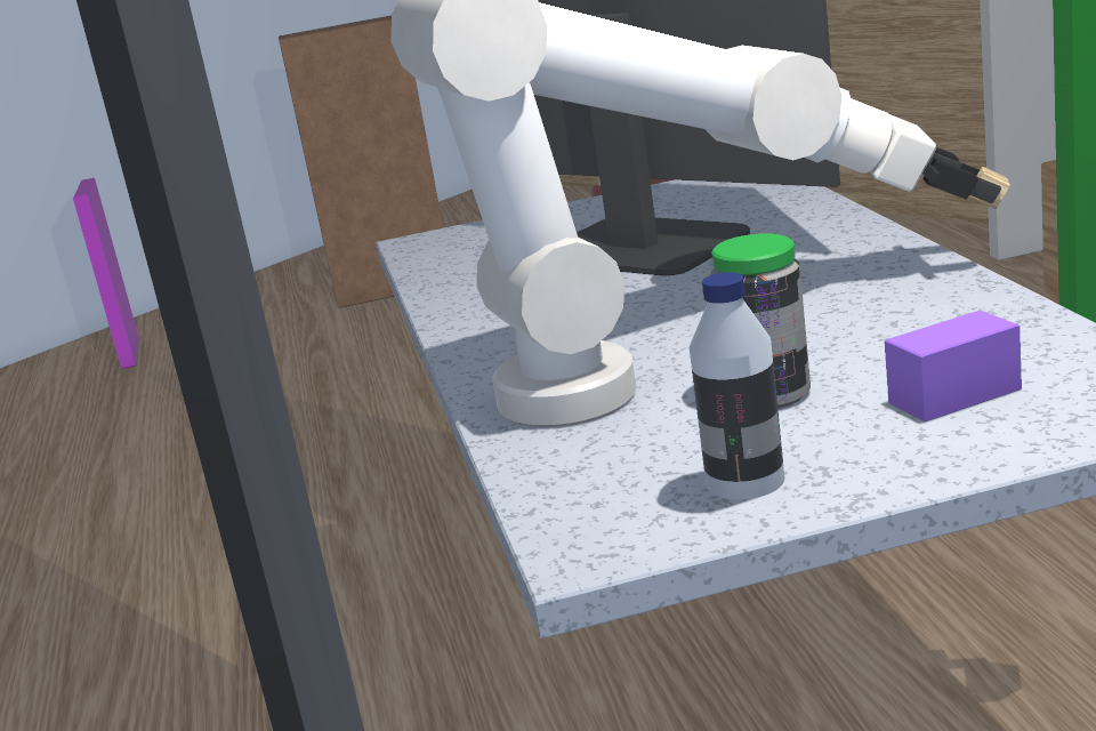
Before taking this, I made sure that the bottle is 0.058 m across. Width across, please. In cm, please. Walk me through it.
Physical size ≈ 5.8 cm (given)
Answer: 5.8 cm
